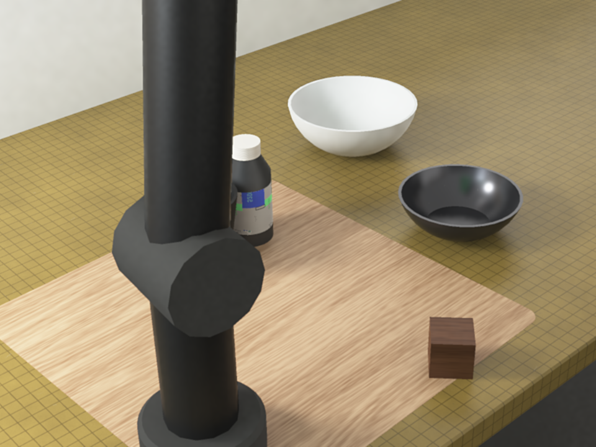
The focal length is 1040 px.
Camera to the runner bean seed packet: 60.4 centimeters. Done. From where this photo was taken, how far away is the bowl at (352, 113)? About 126.1 centimeters from the camera.
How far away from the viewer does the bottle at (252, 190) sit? 100.7 centimeters, roughly.
